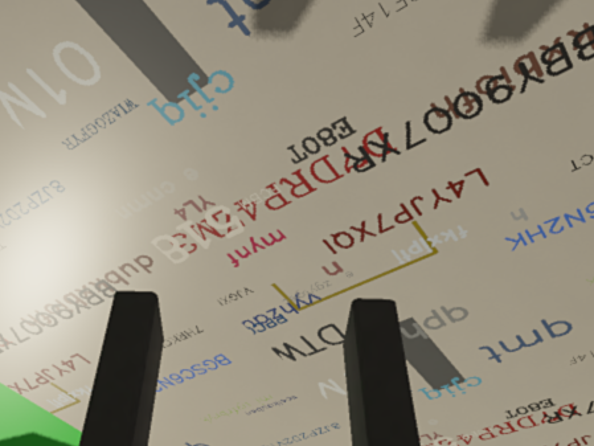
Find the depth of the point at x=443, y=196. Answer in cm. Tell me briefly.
Maybe 13.1 cm.
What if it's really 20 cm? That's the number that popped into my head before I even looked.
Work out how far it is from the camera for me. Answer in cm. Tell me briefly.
I'd estimate 13.1 cm.
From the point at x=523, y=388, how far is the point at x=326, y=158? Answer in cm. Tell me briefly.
Just about 9.8 cm.
